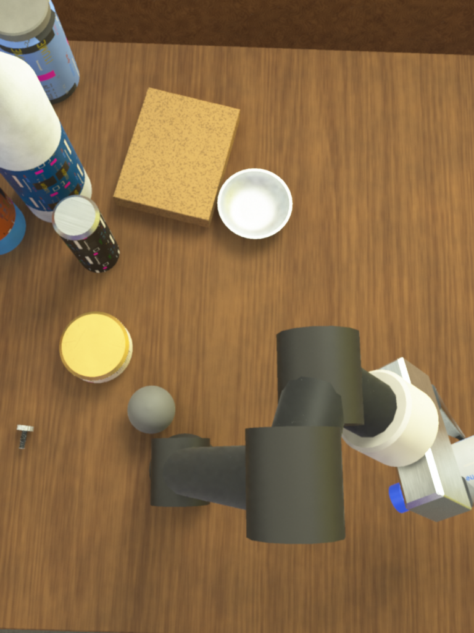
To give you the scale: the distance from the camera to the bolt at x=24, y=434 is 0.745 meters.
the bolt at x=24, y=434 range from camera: 0.745 meters
